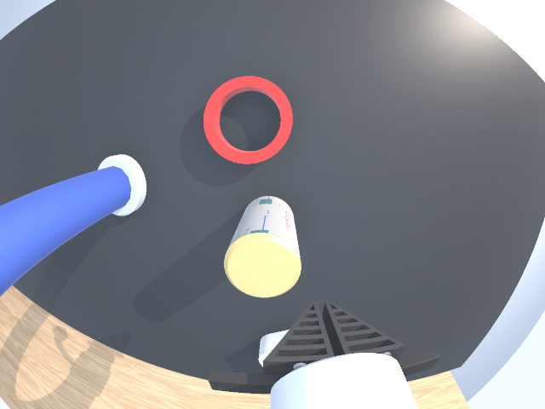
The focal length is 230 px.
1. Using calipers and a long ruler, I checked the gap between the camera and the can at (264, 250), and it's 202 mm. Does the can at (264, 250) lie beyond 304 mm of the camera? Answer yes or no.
no
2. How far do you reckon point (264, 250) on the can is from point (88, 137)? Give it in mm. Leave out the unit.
379
